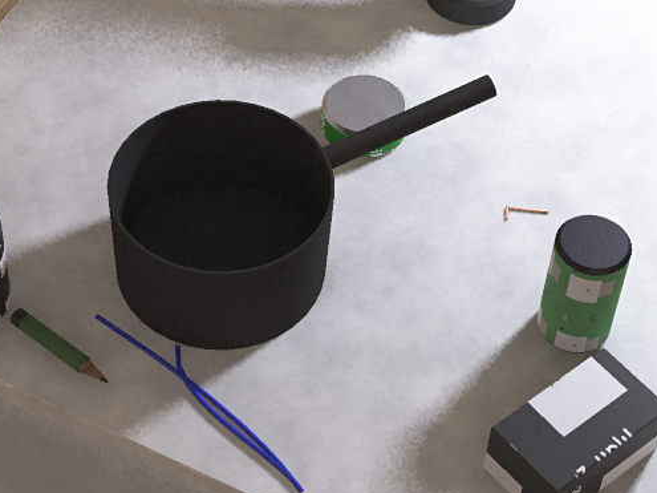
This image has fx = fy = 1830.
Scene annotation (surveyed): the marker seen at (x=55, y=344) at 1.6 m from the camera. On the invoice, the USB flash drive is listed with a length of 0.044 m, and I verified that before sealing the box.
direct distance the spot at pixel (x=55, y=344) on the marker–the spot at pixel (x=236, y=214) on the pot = 0.2 m
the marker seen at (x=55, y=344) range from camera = 1.6 m
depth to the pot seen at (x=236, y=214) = 1.7 m
